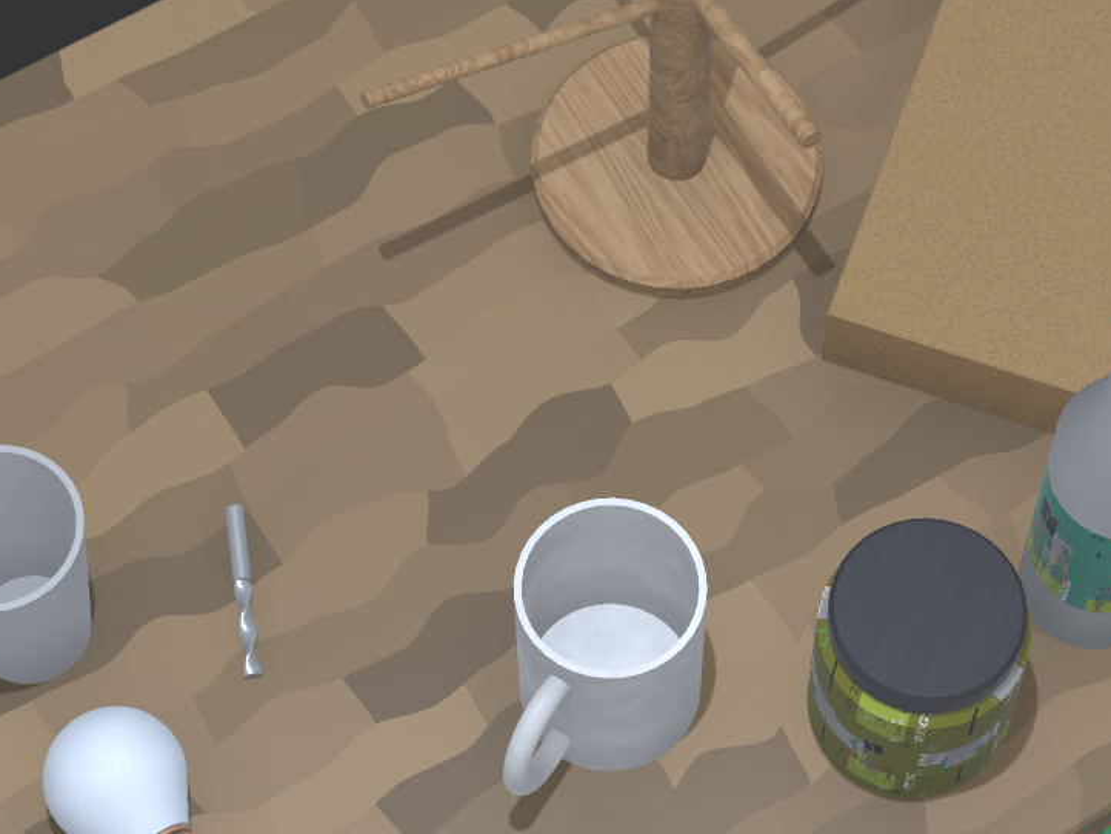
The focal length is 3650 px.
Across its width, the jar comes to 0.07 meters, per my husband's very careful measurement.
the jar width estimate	0.07 meters
